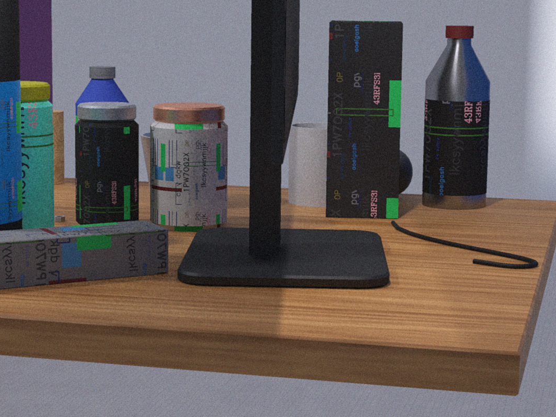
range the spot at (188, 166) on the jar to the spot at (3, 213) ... 9.5 in
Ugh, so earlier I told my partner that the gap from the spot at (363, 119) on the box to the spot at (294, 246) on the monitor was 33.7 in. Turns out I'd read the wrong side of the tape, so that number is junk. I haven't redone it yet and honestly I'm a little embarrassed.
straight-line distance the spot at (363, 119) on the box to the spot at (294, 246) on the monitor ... 9.8 in
